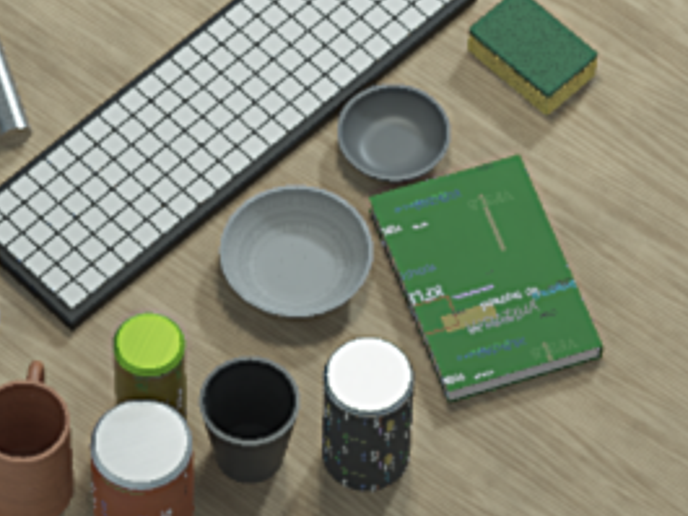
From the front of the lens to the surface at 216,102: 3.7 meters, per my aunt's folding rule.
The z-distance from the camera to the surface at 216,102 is 3.7 meters.
